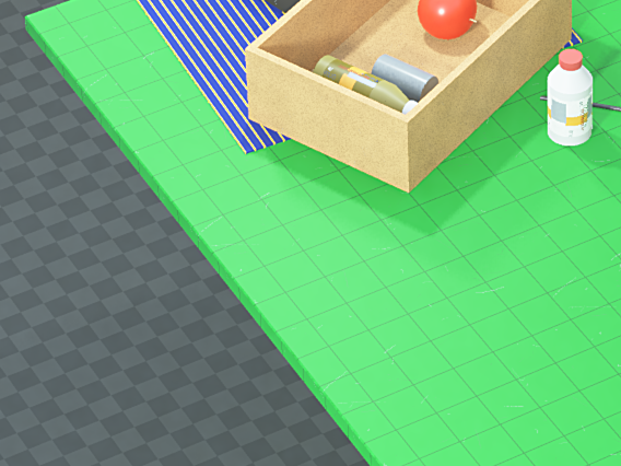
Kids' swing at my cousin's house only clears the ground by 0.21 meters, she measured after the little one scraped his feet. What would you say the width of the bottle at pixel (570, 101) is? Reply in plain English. I'd say 0.06 meters.
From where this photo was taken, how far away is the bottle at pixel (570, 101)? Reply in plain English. Its depth is about 5.1 meters.
